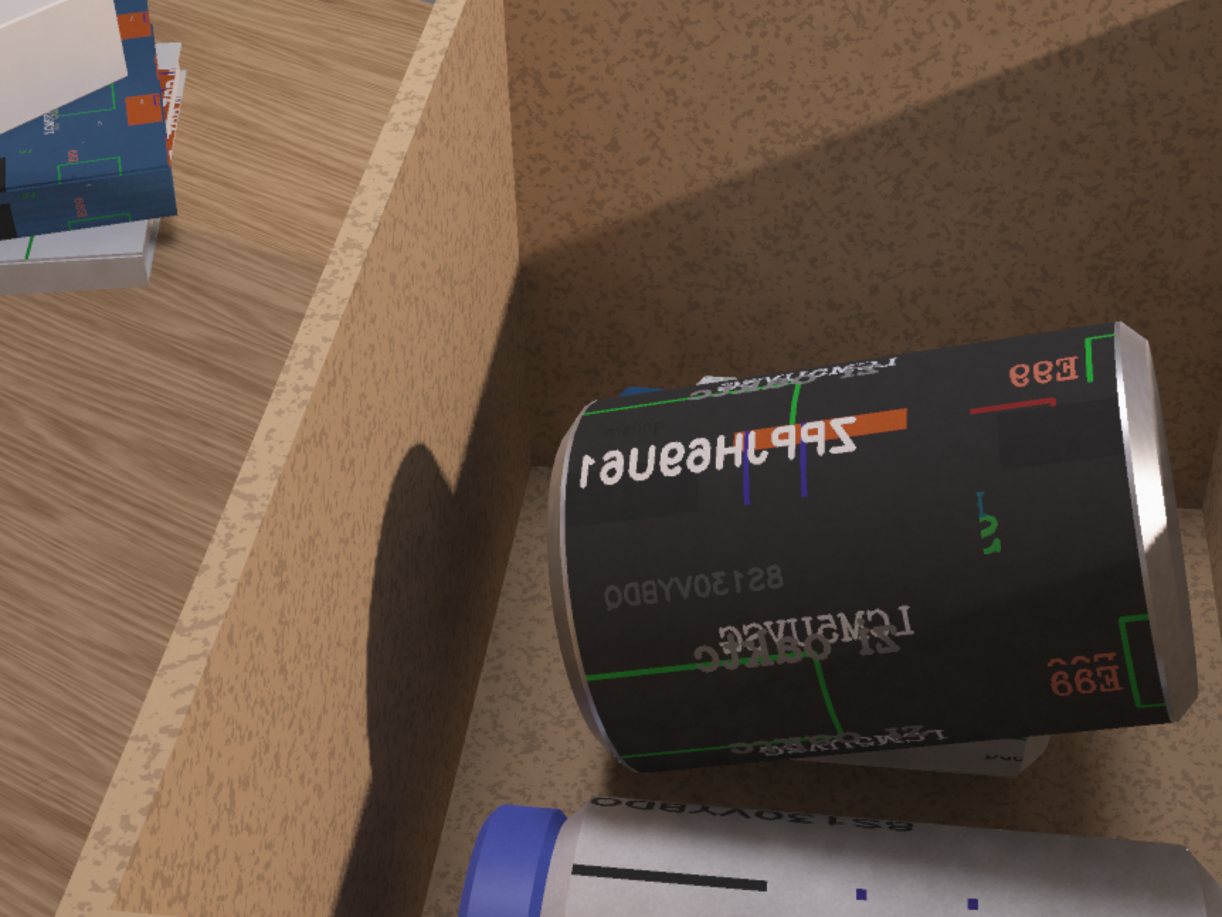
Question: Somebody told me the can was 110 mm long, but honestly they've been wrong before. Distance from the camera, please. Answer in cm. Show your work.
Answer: Real size ≈ 11.0 cm
Edges: (553, 606), (1176, 517)
Size in the image = √((1176 - 553)² + (606 - 517)²) = 629 px
Focal length ≈ 2030 px
Distance = focal length · real size / size in the image = 2030 · 11.0 / 629 = 35.5 cm
